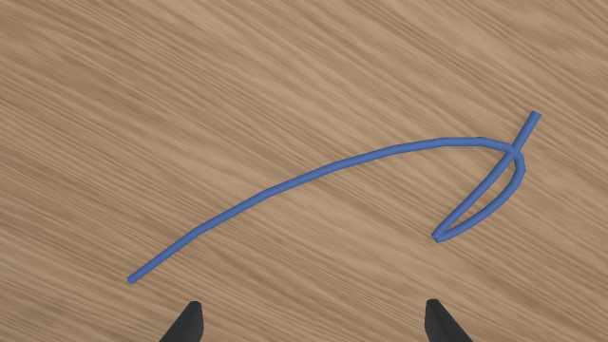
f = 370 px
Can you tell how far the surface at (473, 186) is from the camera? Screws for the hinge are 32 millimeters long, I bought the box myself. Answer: 234 millimeters
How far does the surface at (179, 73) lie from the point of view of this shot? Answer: 215 millimeters
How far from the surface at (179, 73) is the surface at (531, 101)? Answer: 205 millimeters
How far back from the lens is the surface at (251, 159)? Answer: 229 millimeters
